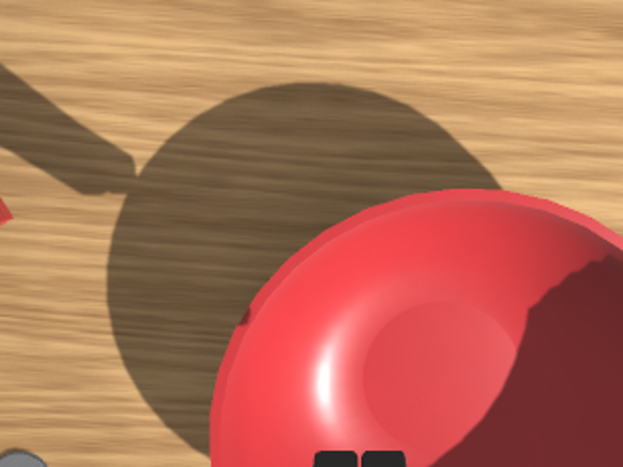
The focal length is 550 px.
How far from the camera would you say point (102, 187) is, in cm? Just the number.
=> 19.9
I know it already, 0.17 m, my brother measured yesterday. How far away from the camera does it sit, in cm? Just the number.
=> 17
